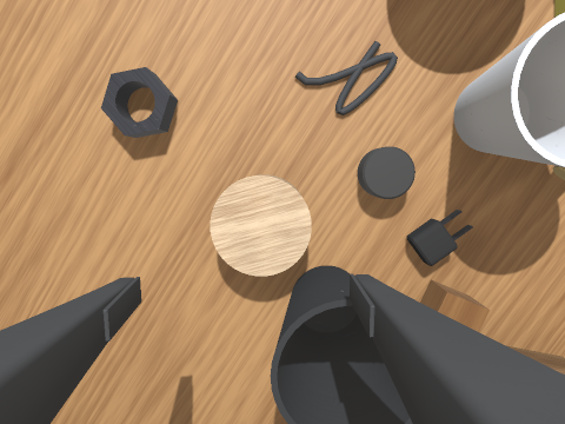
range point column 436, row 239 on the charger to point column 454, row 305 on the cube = 42 mm.
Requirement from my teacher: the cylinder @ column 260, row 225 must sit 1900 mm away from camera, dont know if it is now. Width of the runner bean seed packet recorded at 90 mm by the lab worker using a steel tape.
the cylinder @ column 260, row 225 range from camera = 250 mm.
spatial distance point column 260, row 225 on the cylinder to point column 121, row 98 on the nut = 122 mm.
